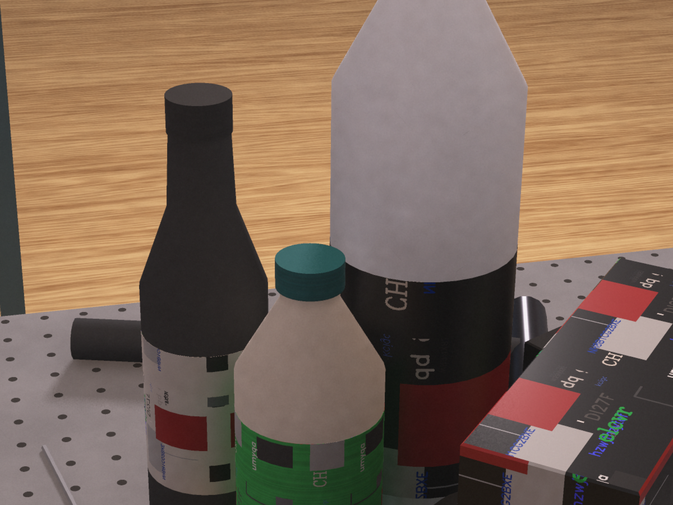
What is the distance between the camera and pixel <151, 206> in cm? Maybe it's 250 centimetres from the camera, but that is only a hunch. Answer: 309.3 centimetres
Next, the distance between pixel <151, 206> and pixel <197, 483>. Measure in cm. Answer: 235.8 centimetres
